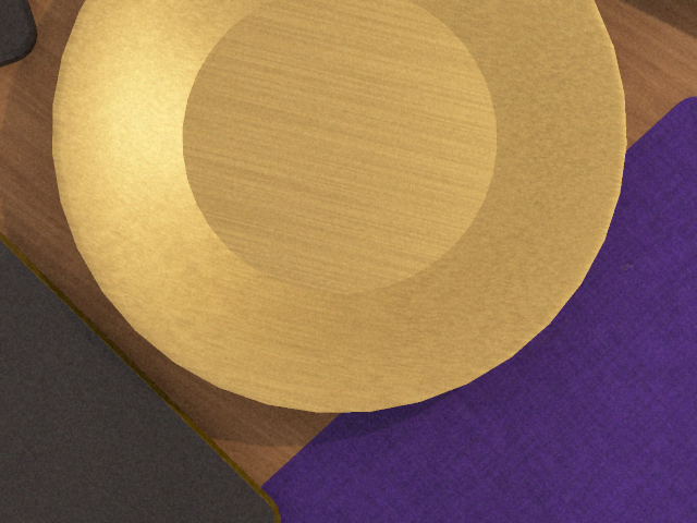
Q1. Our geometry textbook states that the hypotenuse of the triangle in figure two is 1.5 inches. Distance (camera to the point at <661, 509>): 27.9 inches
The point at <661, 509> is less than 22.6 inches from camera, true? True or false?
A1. False

